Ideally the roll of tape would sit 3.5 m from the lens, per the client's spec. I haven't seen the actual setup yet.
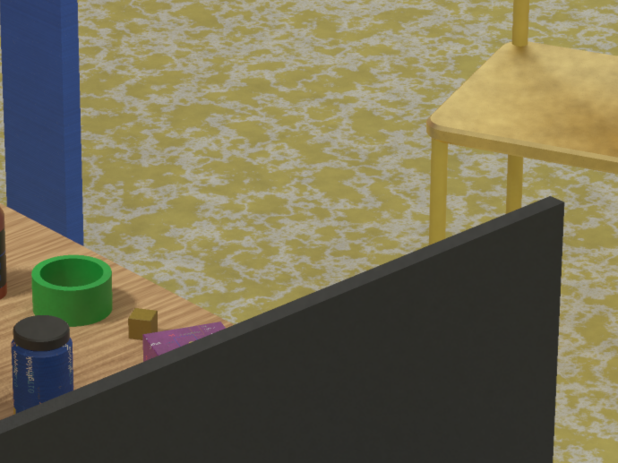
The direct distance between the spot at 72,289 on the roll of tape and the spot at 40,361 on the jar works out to 0.28 m.
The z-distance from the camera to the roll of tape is 3.69 m.
